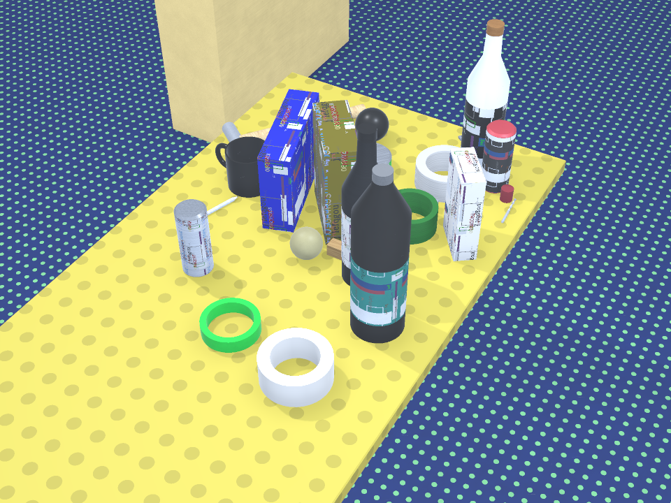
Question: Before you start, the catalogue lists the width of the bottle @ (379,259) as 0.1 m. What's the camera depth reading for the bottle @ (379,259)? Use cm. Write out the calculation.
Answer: True span = 10.0 cm (as stated)
Opposite edges: (350, 253), (409, 254)
Apparent span = √((409 − 350)² + (254 − 253)²) = 59 px
Focal length ≈ 960 px
Depth = focal length × true span ÷ apparent span = 960 × 10.0 ÷ 59 = 162.7 cm
